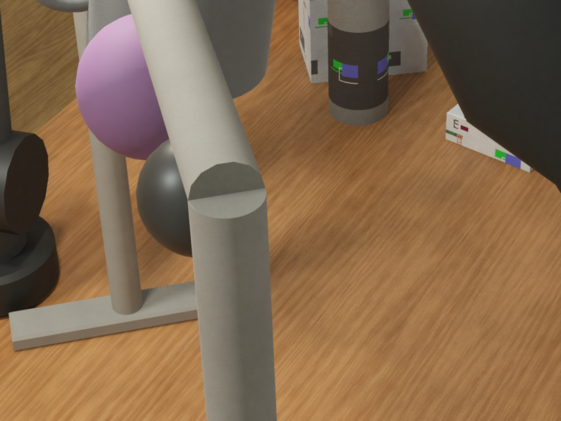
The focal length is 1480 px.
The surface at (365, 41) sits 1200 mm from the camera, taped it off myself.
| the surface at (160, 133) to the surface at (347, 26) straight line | 639 mm |
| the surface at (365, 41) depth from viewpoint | 1200 mm |
